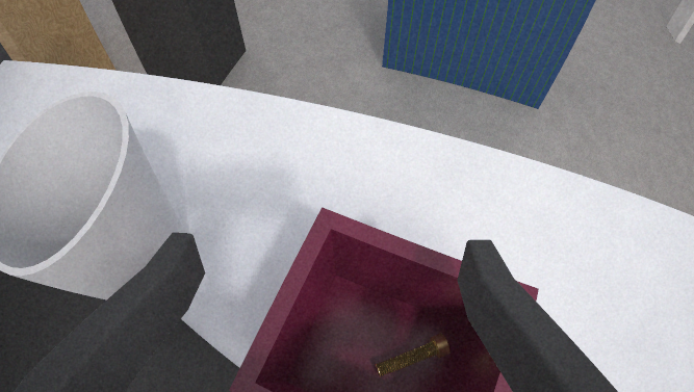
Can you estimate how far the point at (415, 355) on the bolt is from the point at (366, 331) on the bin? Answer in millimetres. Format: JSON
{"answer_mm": 30}
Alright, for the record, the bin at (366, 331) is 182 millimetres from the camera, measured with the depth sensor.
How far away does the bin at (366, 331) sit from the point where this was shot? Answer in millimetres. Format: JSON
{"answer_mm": 182}
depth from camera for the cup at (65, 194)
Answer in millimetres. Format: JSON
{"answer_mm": 159}
